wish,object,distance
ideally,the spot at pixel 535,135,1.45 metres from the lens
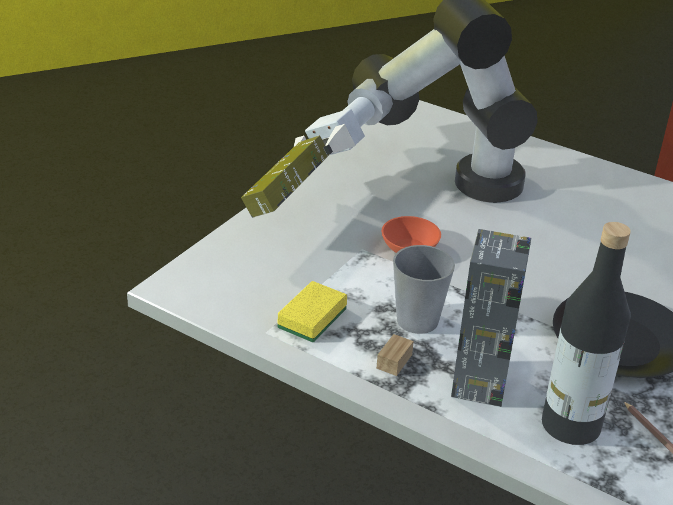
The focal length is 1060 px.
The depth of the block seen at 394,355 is 1.42 metres.
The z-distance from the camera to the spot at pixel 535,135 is 3.84 metres.
